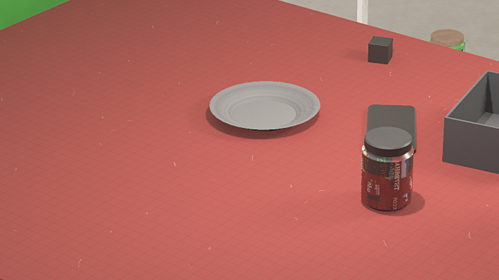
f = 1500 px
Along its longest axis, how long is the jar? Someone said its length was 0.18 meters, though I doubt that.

0.11 meters

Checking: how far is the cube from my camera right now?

2.46 meters

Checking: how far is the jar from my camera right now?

2 meters

